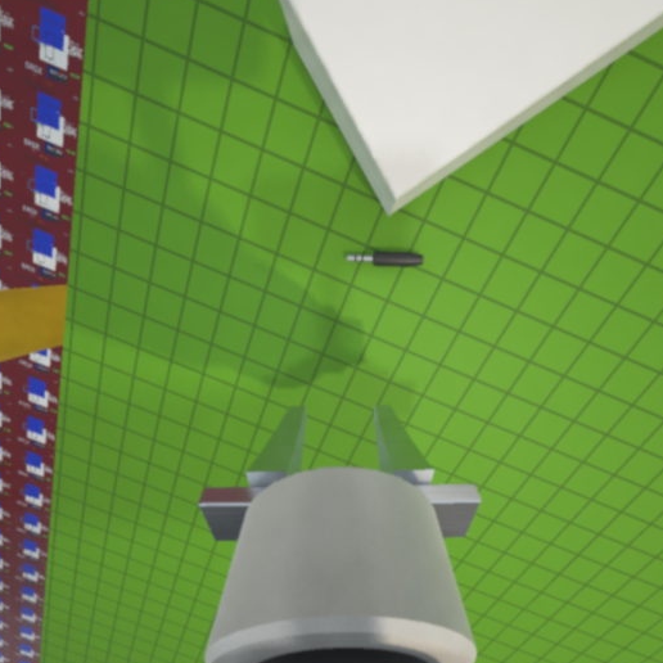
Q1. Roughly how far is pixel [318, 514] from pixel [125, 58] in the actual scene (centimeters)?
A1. Approximately 21.1 cm.

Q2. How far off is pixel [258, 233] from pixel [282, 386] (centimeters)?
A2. Looks like 9.1 cm.

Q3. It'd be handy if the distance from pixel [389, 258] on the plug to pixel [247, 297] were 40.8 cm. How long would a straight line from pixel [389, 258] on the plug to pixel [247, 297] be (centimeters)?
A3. The distance is about 8.4 cm.

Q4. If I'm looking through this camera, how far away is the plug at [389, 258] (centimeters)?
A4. 13.6 cm, roughly.

